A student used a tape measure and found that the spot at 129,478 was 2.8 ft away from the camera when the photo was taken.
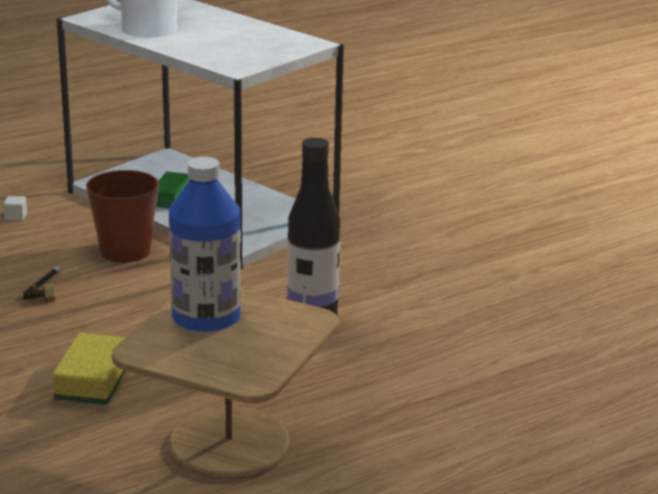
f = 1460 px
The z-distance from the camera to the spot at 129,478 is 2.8 ft.
